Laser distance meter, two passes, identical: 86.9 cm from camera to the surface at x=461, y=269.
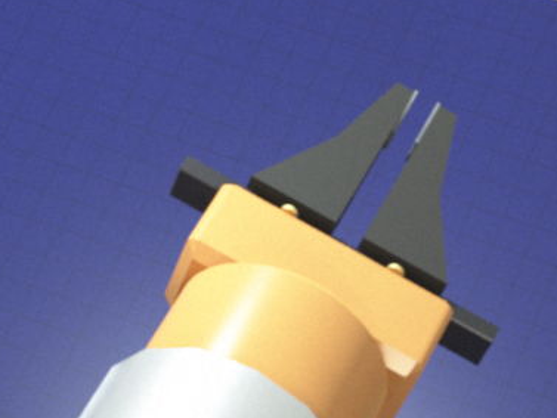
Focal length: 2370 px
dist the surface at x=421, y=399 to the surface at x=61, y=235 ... 15 cm.
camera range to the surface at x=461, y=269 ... 86.9 cm.
